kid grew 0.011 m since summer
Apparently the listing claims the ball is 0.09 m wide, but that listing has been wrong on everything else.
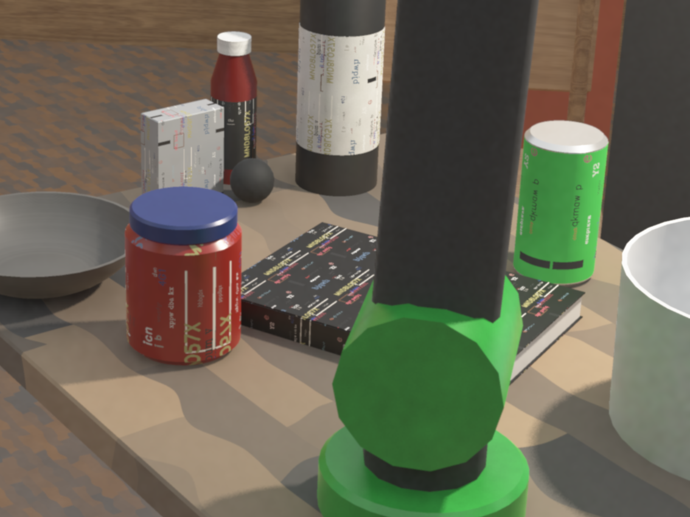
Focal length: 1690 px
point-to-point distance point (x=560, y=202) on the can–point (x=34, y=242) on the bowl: 0.43 m
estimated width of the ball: 0.04 m
